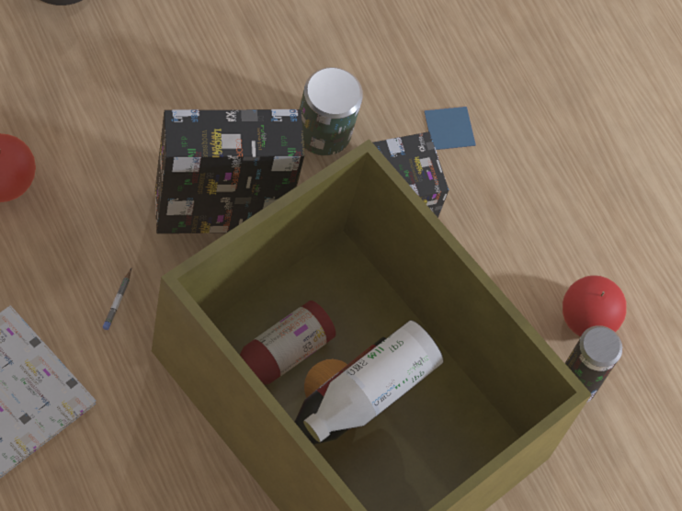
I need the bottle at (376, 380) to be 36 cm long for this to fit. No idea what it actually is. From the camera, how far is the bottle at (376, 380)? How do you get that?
Physical span ≈ 17.1 cm
Edge pixels: (310, 432), (430, 338)
Span in pixels = √((430 − 310)² + (432 − 338)²) = 152 px
Focal length ≈ 1980 px
Distance = focal length × physical span / span in pixels = 1980 × 17.1 / 152 = 222.8 cm
